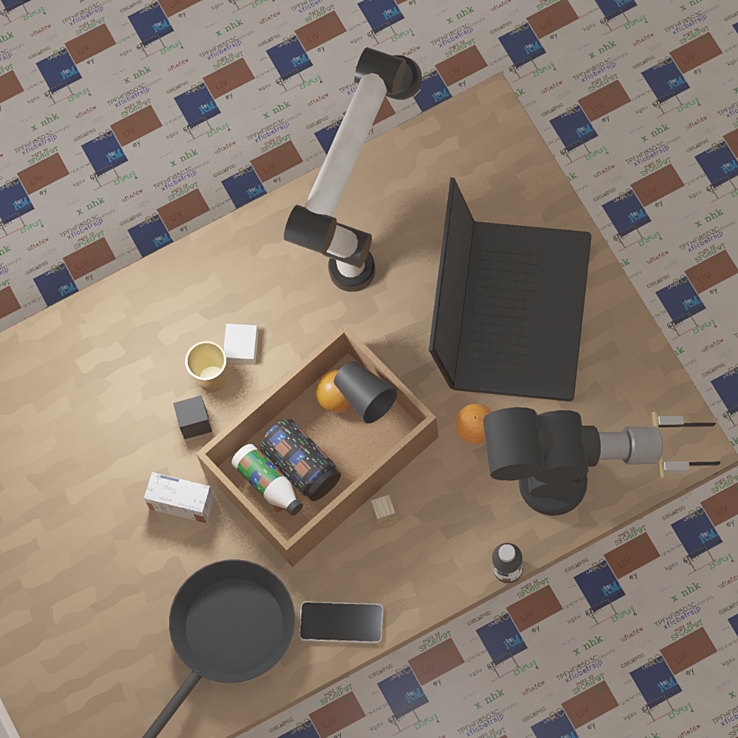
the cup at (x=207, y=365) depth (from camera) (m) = 5.56
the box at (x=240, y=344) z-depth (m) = 5.54
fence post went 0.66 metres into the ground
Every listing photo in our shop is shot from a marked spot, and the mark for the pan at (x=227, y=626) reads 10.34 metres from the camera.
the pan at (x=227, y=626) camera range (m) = 10.34
